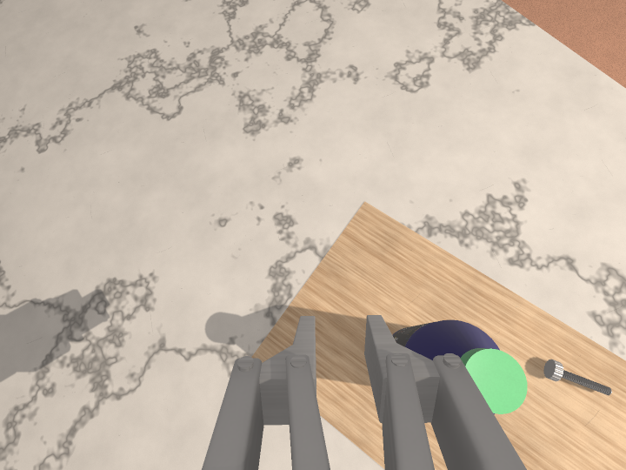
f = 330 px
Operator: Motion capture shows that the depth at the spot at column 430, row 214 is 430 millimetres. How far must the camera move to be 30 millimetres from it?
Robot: 400 millimetres.
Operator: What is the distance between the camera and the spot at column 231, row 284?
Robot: About 424 millimetres.
